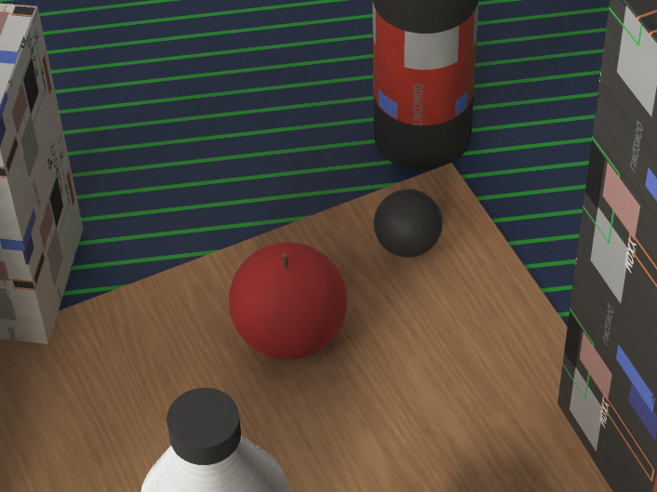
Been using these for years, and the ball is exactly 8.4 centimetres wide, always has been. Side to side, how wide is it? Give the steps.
True size = 8.4 cm (your figure)
No estimate is needed, so the answer is 8.4 cm.
